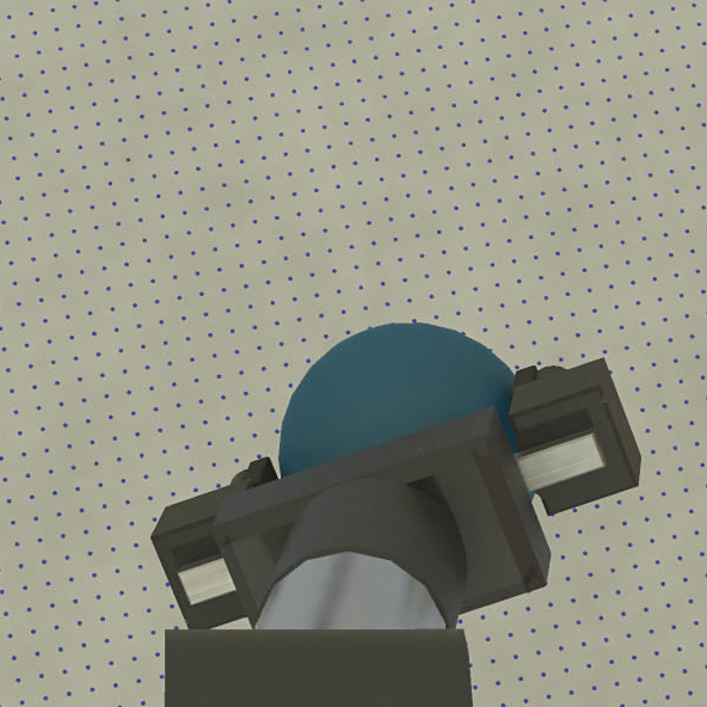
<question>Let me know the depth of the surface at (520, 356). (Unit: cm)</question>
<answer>191.3 cm</answer>
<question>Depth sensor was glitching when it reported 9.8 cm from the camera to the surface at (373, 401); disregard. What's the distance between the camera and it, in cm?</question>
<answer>87.1 cm</answer>
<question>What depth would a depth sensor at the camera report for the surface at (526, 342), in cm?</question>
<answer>191.6 cm</answer>
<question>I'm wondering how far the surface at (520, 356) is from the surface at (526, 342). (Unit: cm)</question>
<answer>0.9 cm</answer>
